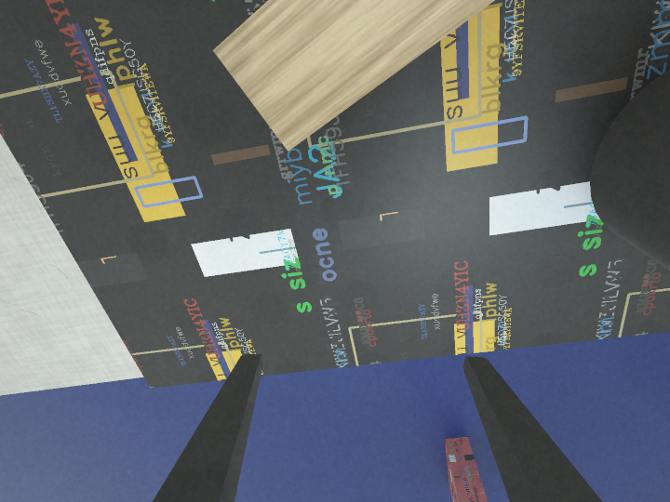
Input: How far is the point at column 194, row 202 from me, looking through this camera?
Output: around 190 mm
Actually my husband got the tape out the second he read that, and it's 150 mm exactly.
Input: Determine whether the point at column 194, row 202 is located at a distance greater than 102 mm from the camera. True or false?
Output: true
